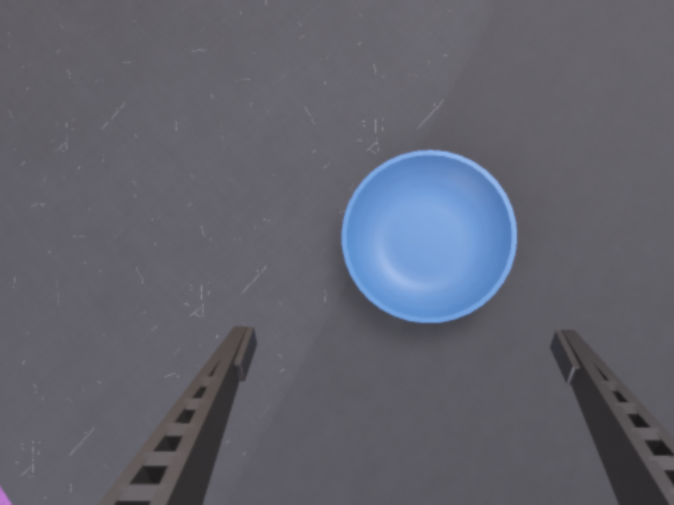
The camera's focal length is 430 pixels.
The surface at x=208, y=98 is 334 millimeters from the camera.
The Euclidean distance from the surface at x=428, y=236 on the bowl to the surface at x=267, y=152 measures 134 millimeters.
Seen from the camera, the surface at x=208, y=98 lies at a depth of 334 millimeters.
